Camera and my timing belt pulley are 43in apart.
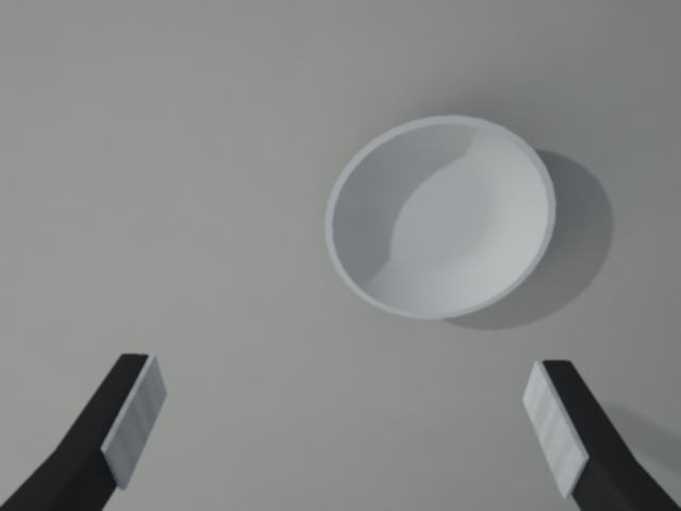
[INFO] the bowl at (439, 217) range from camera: 8in
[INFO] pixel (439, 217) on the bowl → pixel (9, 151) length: 8in
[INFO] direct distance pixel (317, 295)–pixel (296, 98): 4in
